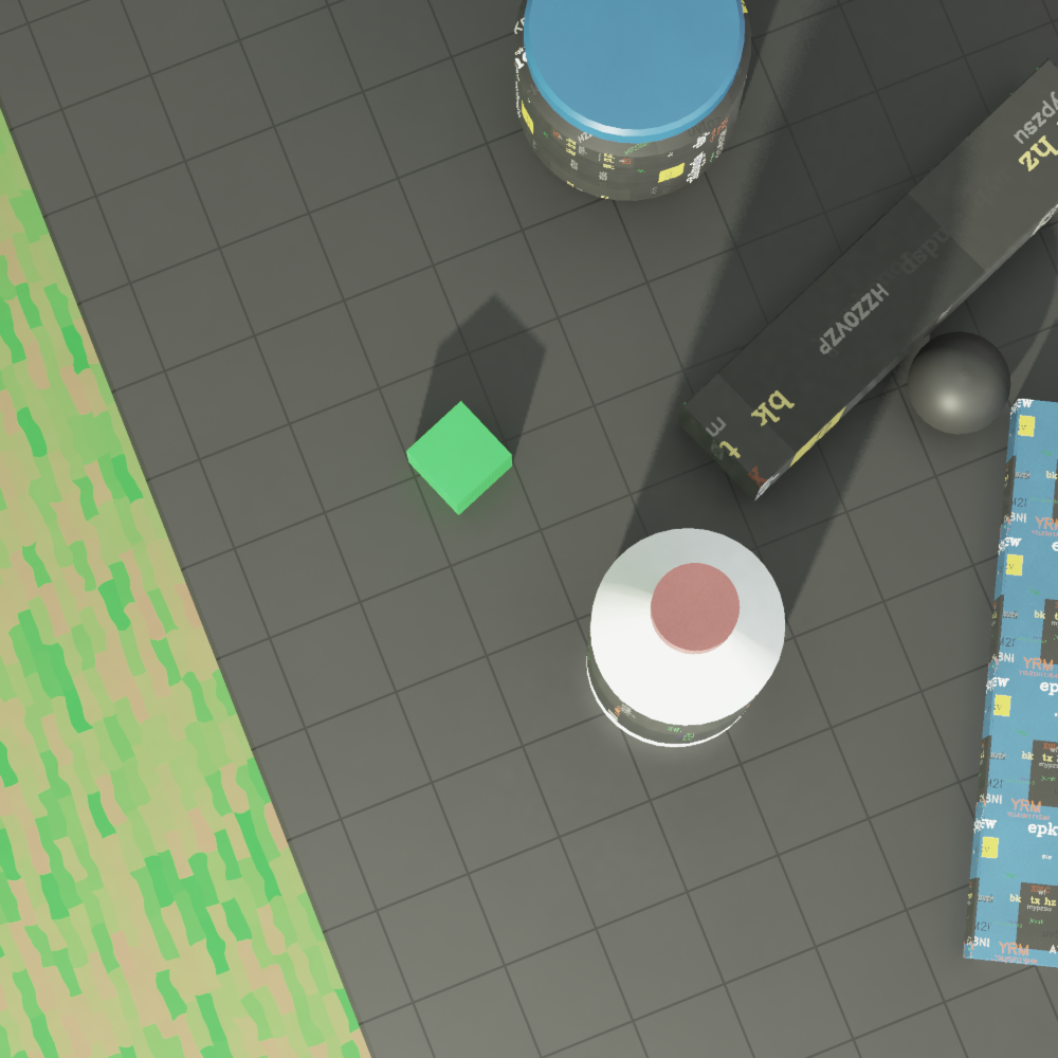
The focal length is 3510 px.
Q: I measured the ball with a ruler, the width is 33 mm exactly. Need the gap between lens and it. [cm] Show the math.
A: Real size ≈ 3.3 cm, as given
Edges: (908, 382), (1009, 382)
Size in pixels = 1009 - 908 = 101 px
Depth = focal length · real size / size in pixels = 3510 · 3.3 / 101 = 114.7 cm
